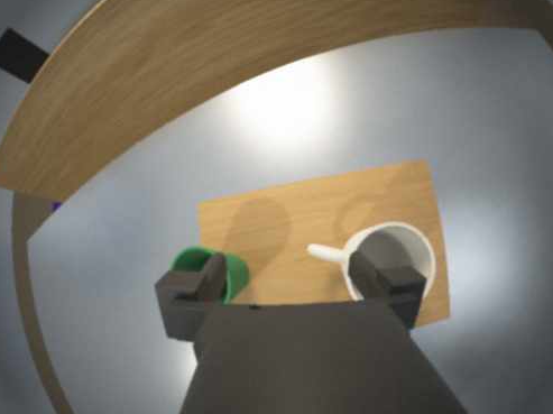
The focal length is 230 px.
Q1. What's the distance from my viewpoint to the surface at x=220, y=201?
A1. 12.6 in

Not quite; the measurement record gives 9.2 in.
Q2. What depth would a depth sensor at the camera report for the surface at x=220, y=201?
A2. 9.2 in

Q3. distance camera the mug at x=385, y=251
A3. 7.3 in

